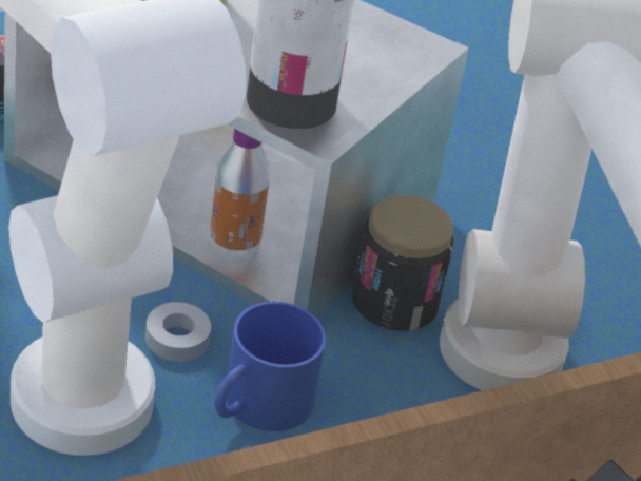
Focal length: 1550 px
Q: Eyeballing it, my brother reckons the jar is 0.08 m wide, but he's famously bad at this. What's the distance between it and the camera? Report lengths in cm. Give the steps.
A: Actual span: about 8.5 cm
Opposite edges: (360, 254), (446, 271)
Span in pixels = sqrt((446 - 360)^2 + (271 - 254)^2) = 88 px
Distance from the camera = focal length * actual span / span in pixels = 1550 * 8.5 / 88 = 149.7 cm
